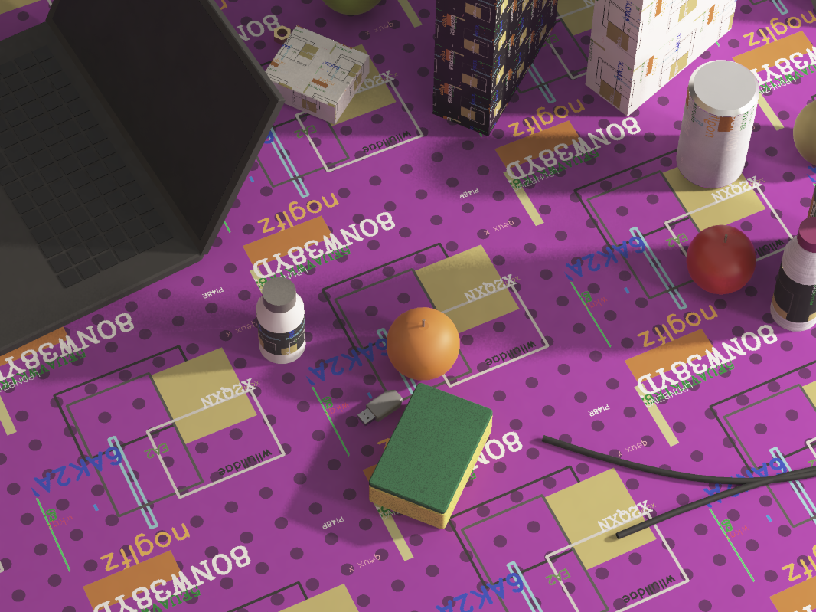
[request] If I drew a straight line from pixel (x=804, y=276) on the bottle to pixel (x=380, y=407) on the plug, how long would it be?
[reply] 40 cm
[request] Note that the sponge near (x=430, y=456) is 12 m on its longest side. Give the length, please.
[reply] It looks closer to 12 cm, so I'd double-check that 12 m.
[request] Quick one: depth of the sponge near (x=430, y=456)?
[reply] 217 cm
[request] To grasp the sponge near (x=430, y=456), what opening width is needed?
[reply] 8 cm
